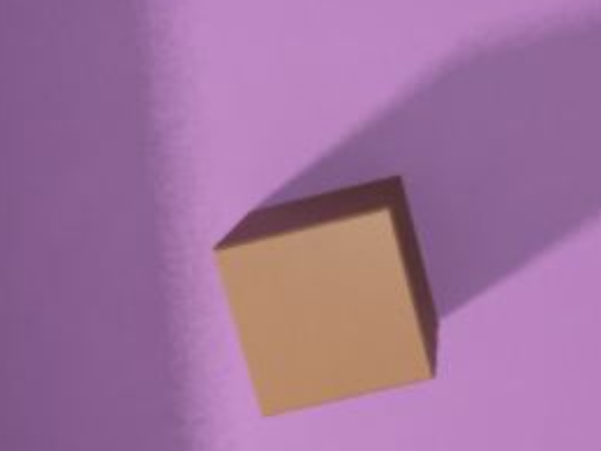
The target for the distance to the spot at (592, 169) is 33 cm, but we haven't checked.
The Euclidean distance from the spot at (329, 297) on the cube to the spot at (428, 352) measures 2.5 cm.
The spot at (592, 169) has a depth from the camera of 24.3 cm.
